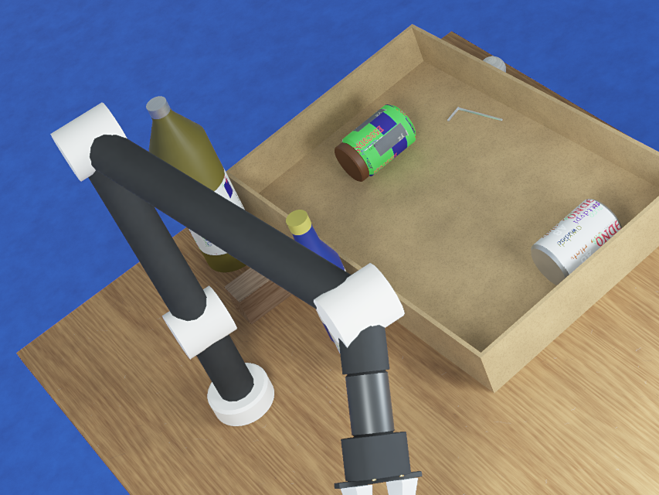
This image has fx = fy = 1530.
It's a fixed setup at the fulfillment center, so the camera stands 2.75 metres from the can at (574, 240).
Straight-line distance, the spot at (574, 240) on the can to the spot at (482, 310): 0.22 metres.
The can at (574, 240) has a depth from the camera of 2.75 metres.
